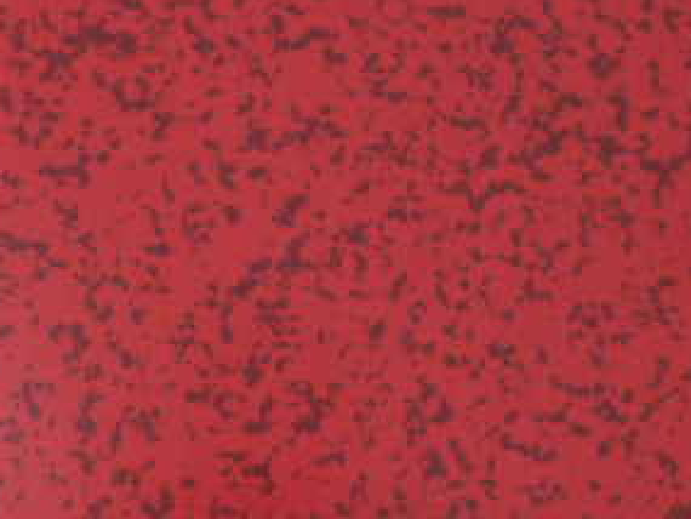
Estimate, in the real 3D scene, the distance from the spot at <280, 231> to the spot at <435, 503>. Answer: about 9.2 cm
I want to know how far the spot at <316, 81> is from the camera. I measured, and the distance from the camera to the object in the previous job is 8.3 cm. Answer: about 28 cm
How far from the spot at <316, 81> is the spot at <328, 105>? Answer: about 0.8 cm
